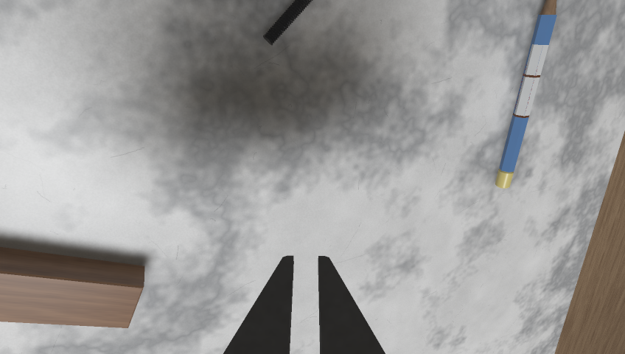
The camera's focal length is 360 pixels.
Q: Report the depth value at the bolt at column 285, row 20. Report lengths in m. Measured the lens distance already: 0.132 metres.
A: The stated value is 0.132 metres.
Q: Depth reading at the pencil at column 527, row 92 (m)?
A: The camera is 0.191 metres from the pencil at column 527, row 92.
